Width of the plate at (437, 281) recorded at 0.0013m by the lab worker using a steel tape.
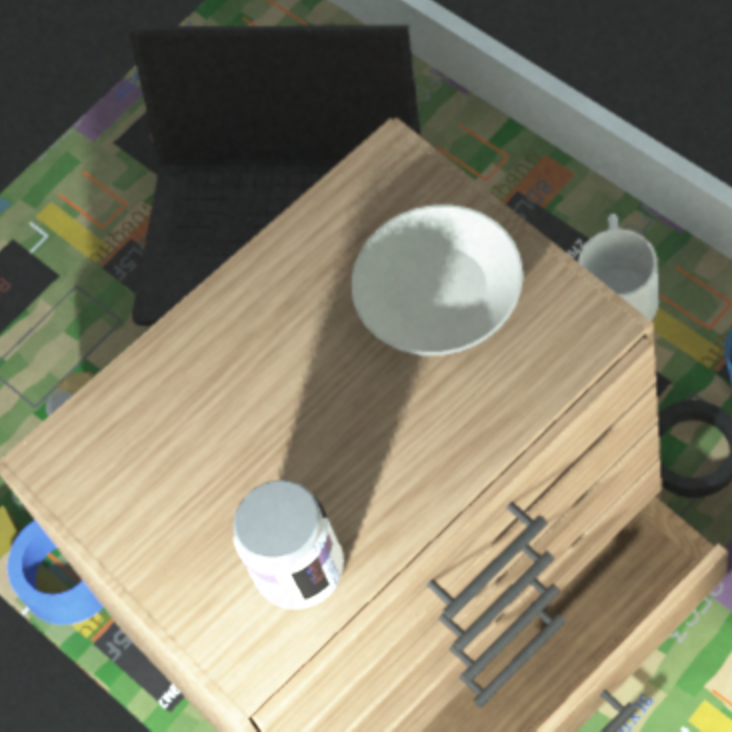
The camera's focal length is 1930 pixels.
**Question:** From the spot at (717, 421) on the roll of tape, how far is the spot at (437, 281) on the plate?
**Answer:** 0.47m

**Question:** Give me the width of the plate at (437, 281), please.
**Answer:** 0.0013m can't be right. It looks like about 0.15m.

